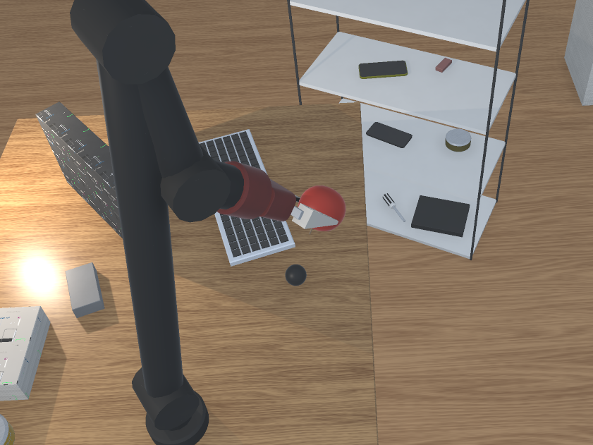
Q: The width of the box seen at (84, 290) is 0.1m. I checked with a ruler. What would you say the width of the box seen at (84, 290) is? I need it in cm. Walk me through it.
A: Physical size = 10.0 cm (given)
So the width is 10.0 cm.
